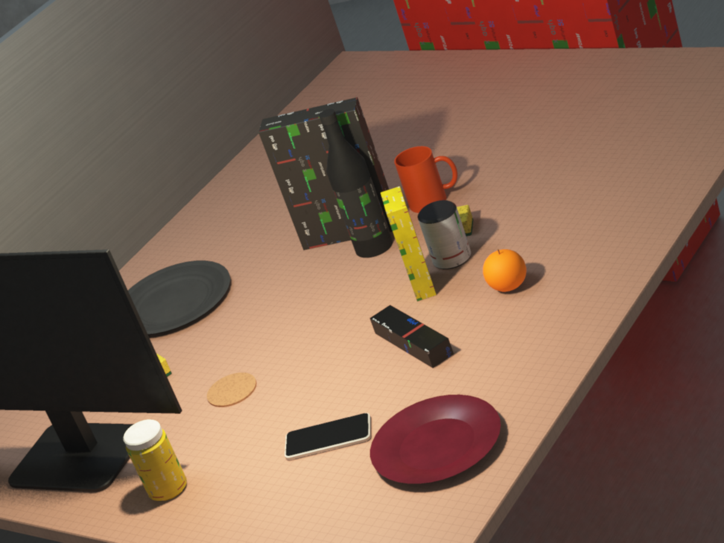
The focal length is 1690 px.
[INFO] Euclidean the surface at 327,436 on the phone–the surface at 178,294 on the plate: 0.67 meters
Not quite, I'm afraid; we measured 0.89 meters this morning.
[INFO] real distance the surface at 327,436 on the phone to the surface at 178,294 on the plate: 0.89 meters
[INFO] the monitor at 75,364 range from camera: 3.75 meters
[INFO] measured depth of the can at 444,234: 4.1 meters
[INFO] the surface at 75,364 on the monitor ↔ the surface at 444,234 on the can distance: 0.95 meters
